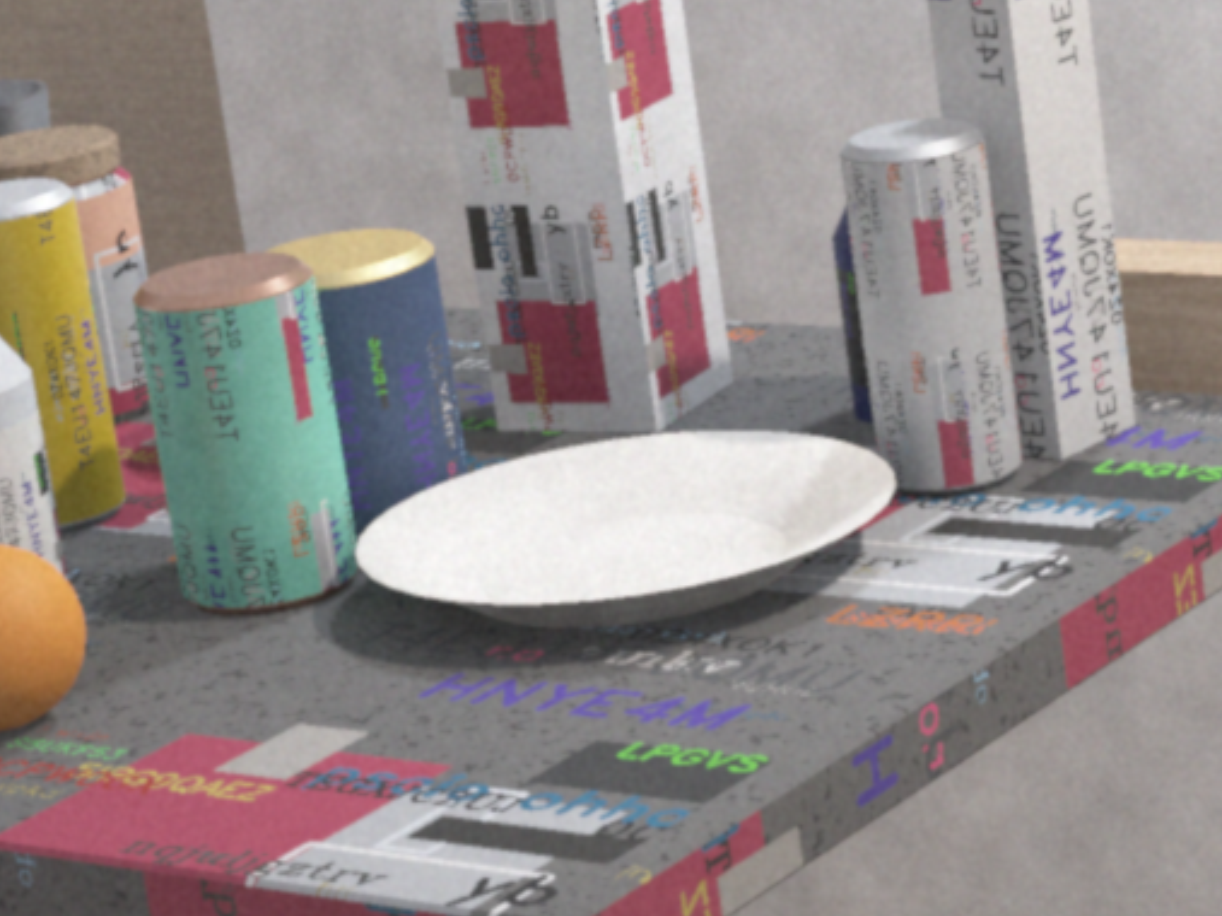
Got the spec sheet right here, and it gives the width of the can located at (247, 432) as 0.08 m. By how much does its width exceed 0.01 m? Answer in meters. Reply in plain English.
It works out to 0.07 m.

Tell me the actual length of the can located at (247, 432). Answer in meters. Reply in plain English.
0.16 m.

